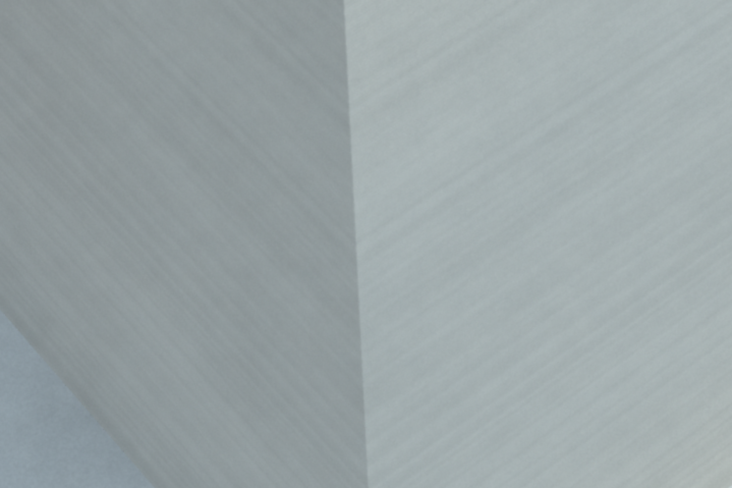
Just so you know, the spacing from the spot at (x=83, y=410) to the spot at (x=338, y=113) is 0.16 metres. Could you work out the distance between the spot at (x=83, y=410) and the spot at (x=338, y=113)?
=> 0.16 metres
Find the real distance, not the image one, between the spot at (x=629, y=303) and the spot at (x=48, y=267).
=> ~0.096 metres
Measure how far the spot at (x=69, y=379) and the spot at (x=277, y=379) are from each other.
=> ~0.096 metres
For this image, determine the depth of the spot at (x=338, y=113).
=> ~0.224 metres
